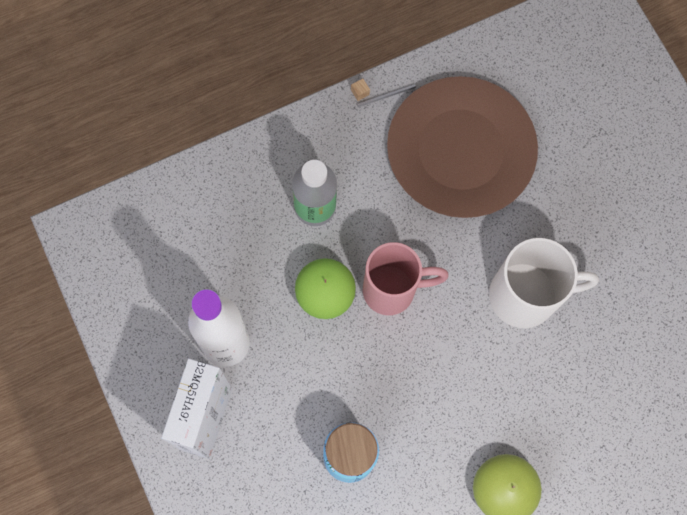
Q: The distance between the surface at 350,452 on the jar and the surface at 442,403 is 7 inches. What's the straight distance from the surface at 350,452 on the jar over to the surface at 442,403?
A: 7 inches
